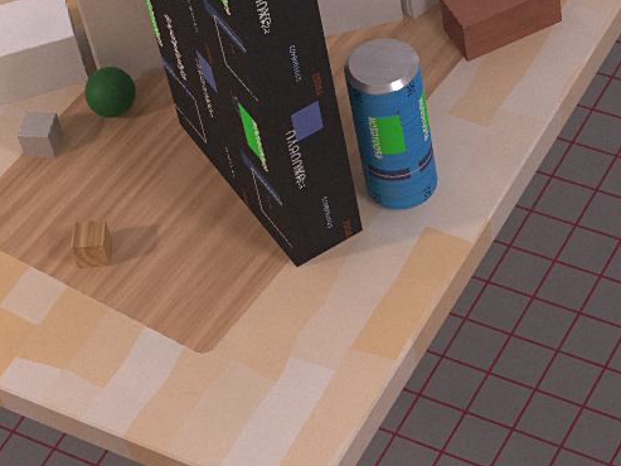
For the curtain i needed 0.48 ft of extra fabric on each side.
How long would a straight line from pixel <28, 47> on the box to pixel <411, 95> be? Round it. 1 ft
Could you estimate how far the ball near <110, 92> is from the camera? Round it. 6 ft
